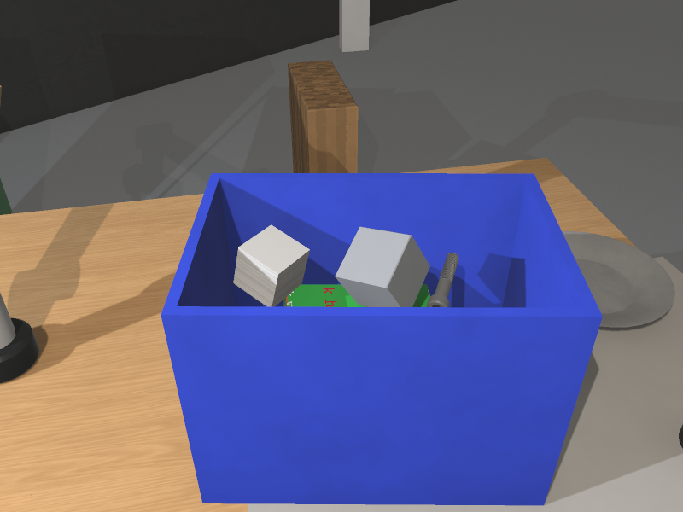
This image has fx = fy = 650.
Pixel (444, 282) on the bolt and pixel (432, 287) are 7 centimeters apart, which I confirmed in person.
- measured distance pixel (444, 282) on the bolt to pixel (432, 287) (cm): 7
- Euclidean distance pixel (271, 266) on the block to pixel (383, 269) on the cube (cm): 6.6
